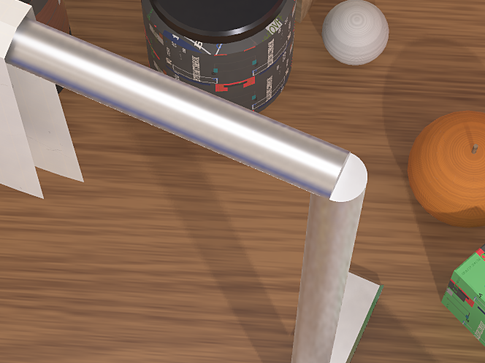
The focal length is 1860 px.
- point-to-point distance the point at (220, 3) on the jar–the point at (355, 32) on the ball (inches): 5
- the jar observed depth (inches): 40
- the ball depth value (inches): 43
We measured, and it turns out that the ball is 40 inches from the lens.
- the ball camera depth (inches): 40
